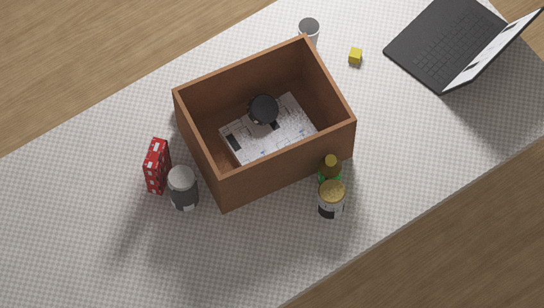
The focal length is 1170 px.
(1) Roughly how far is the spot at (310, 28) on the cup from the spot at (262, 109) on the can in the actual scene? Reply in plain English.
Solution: It's about 0.31 metres.
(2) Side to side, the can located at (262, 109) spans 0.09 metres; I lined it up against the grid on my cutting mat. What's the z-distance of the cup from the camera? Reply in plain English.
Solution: The camera is 3.37 metres from the cup.
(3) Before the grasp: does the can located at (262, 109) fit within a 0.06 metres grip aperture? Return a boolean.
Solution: False
